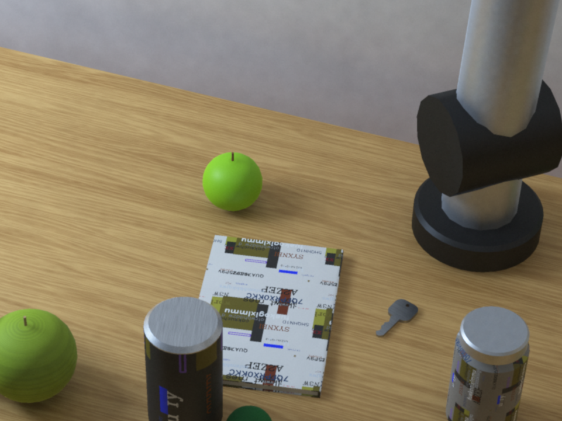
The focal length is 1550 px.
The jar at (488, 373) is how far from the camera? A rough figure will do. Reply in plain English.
The jar at (488, 373) sits 1.3 m from the camera.
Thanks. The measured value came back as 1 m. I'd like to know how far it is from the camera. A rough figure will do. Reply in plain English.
Seen from the camera, the jar at (488, 373) lies at a depth of 1 m.
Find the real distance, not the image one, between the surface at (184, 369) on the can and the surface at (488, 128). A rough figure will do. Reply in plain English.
The distance from the surface at (184, 369) on the can to the surface at (488, 128) is 0.3 m.
